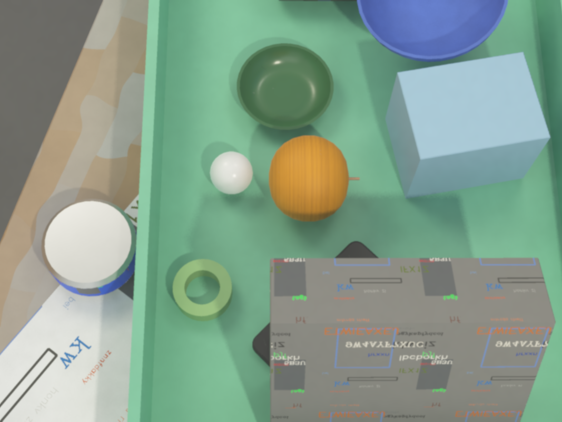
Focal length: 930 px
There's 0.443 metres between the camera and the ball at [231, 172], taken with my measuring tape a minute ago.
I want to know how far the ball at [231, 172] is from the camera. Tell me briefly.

The depth is 0.443 metres.

